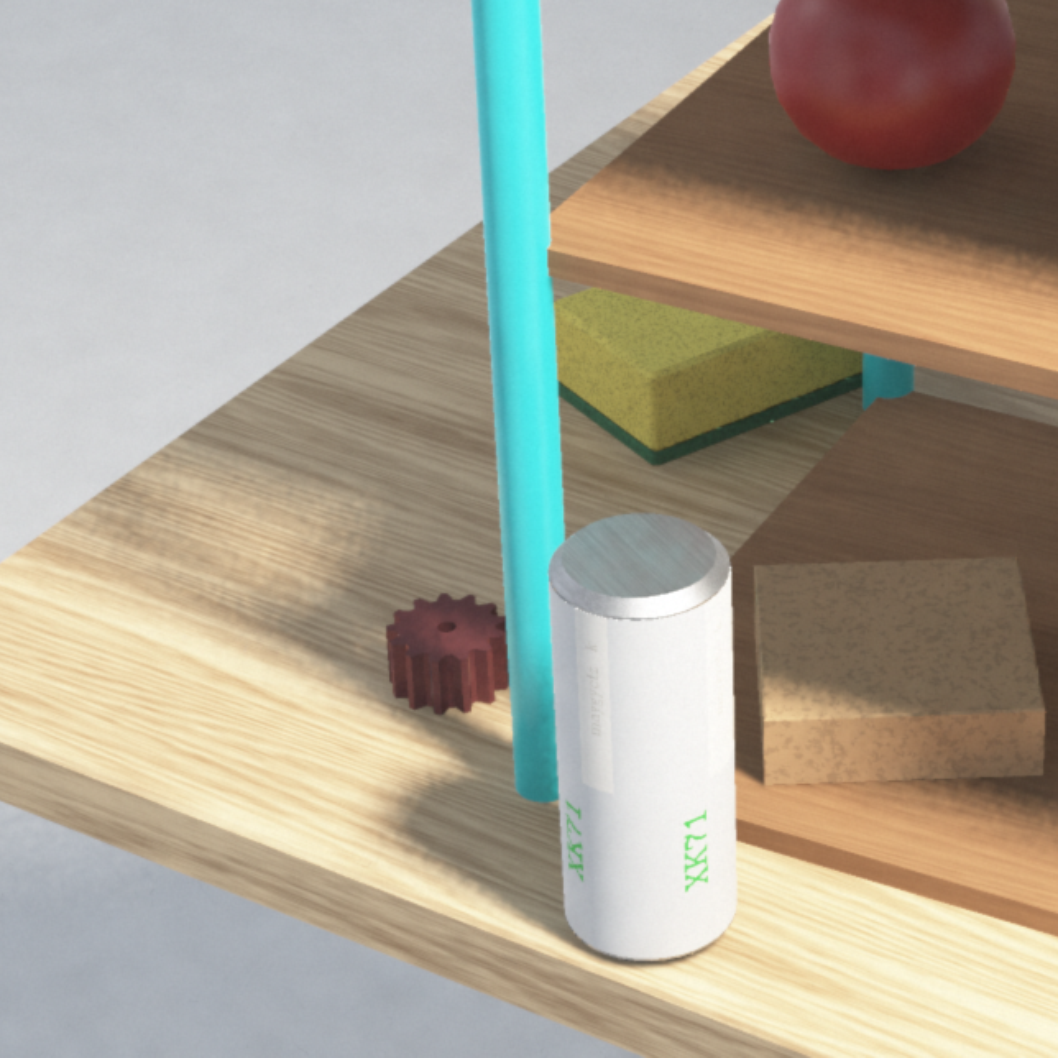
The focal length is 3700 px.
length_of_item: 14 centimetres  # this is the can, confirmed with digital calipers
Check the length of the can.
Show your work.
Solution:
Actual size ≈ 14.0 cm, as given
So the length is 14.0 cm.
